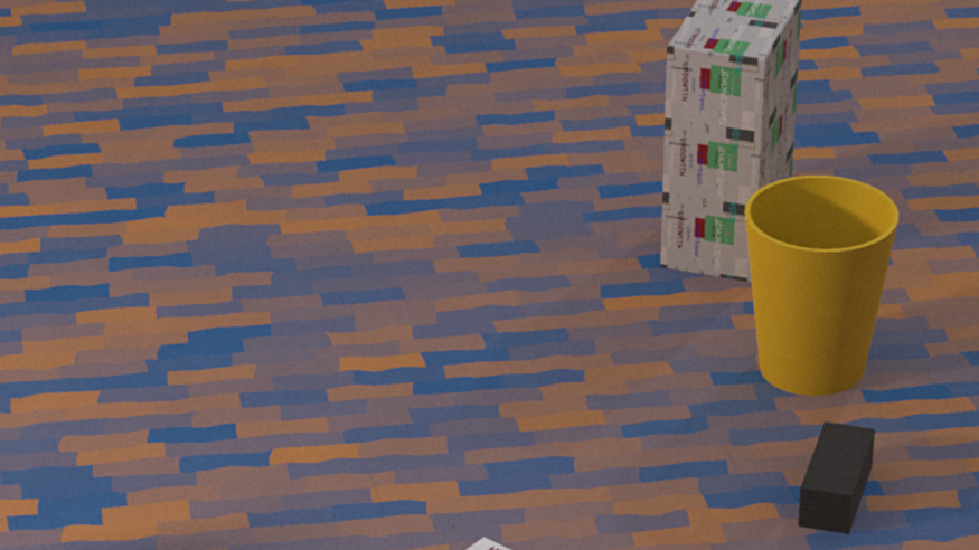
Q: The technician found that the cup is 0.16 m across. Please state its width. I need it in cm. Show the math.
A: Actual size = 16.0 cm (your figure)
There's nothing to calculate: the width is 16.0 cm.
